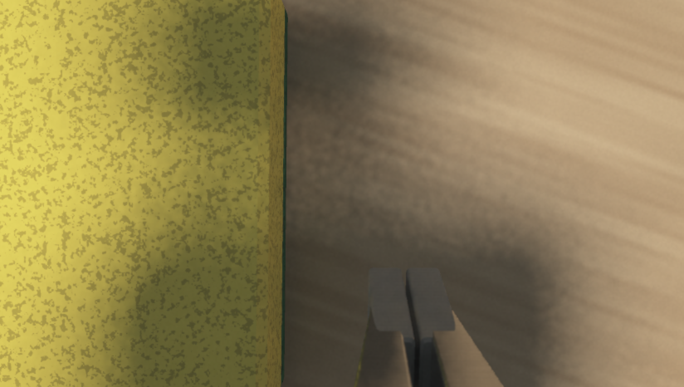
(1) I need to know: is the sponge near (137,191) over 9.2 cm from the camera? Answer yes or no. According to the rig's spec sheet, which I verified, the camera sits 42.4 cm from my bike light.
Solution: Yes.
